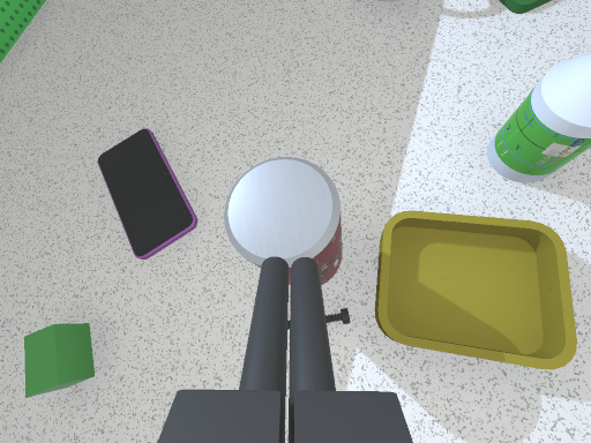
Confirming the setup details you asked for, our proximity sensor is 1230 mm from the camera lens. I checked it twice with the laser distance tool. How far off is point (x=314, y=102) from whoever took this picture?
About 324 mm
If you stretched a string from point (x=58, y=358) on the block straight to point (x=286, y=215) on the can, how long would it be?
About 243 mm
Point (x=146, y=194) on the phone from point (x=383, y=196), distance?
About 248 mm
